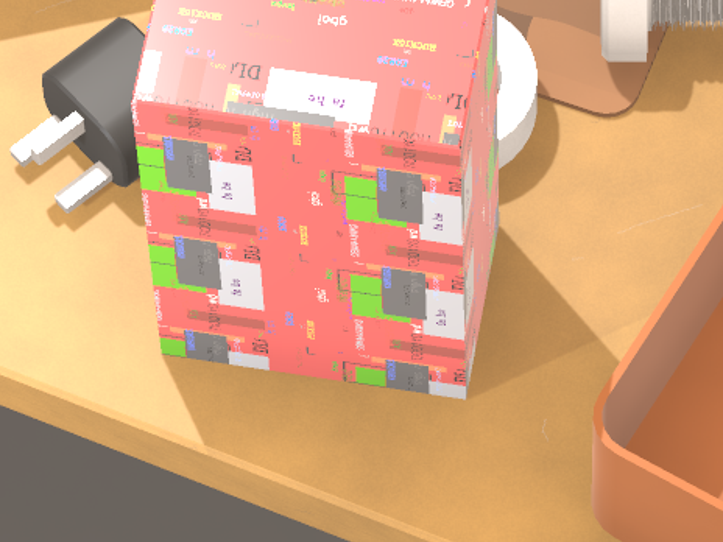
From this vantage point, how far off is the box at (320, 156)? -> 5.9 ft
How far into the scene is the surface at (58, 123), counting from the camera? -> 6.4 ft
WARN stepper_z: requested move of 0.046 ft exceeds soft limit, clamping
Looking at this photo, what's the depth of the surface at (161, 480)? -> 9.6 ft
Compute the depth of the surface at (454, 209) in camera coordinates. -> 5.9 ft
